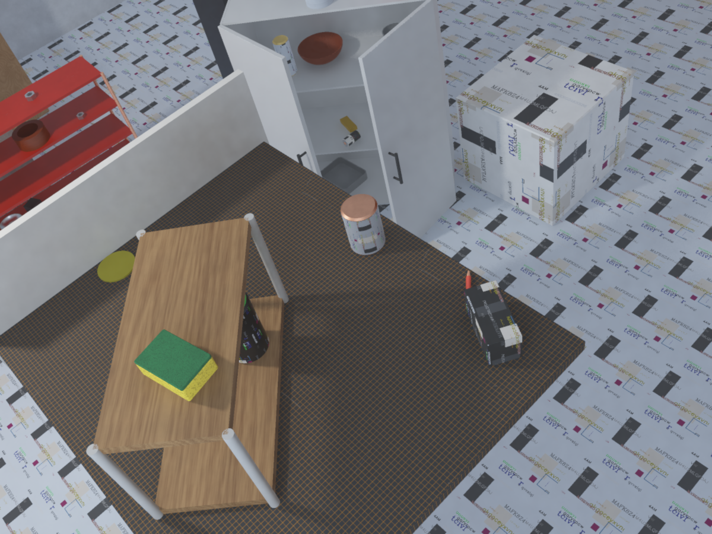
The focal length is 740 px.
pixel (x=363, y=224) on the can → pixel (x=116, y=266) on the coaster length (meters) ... 0.575
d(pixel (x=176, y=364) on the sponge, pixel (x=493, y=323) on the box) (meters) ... 0.535
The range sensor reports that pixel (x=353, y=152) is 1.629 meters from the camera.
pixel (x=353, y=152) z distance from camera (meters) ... 1.629
